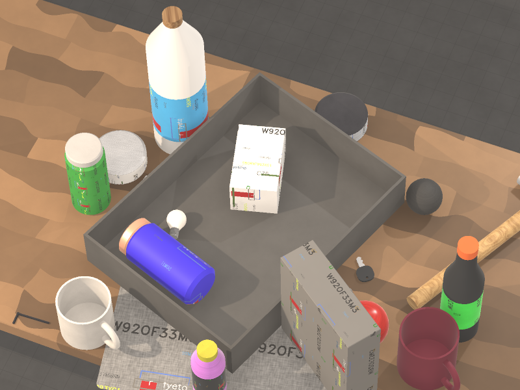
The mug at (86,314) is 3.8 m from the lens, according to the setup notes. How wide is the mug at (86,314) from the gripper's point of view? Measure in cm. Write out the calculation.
Distance = 380.0 cm, as given
Edge pixels: (58, 320), (112, 310)
Size in the image = sqrt((112 - 58)**2 + (320 - 310)**2) = 55 px
Focal length ~ 2160 px
Physical size = distance * size in the image / focal length = 380.0 * 55 / 2160 = 9.7 cm
